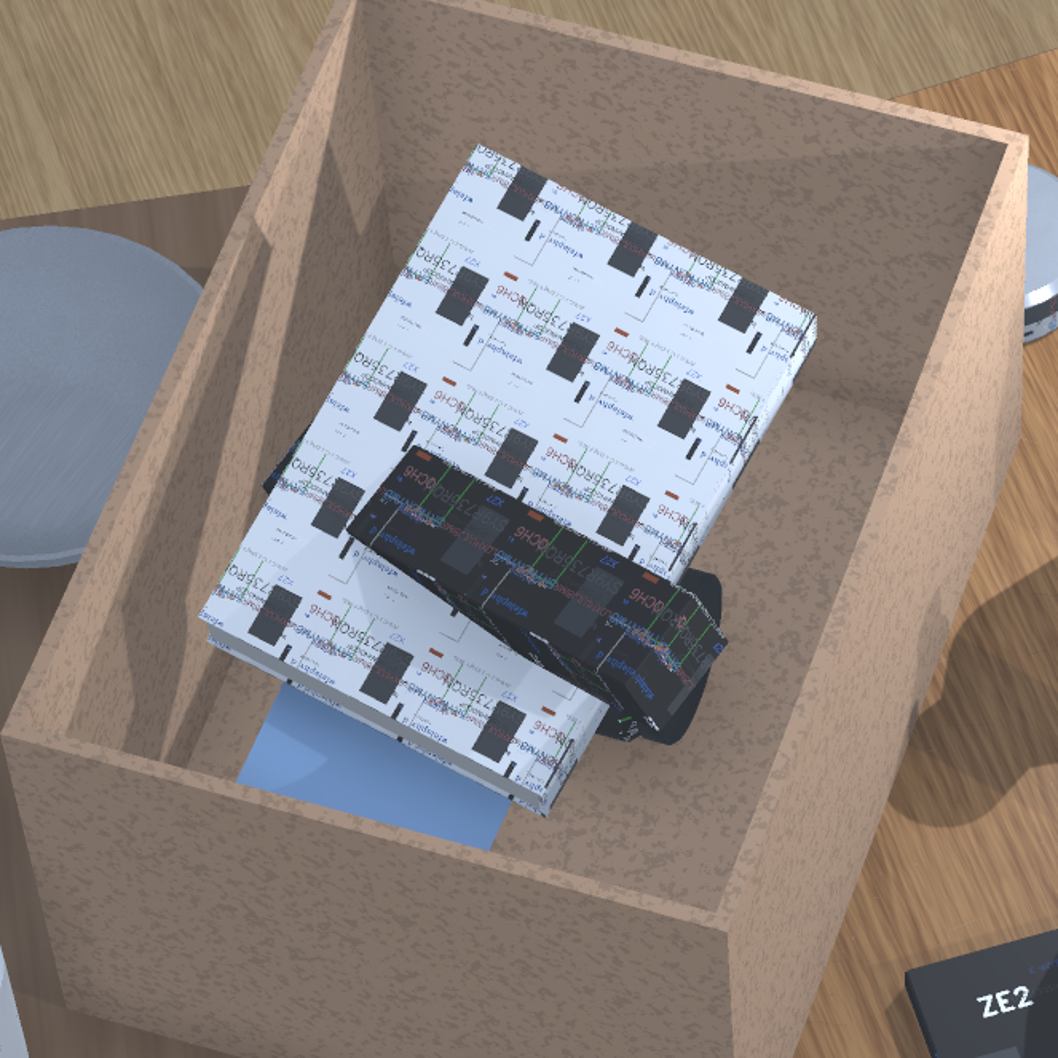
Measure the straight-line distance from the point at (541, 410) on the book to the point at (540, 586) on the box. Around 0.1 metres.
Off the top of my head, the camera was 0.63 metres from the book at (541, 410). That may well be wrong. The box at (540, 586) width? Around 0.05 metres.
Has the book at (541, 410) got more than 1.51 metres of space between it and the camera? Yes.
